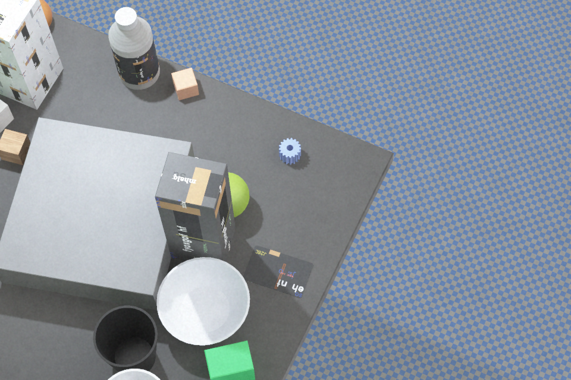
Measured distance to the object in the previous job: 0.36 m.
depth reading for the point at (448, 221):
2.55 m
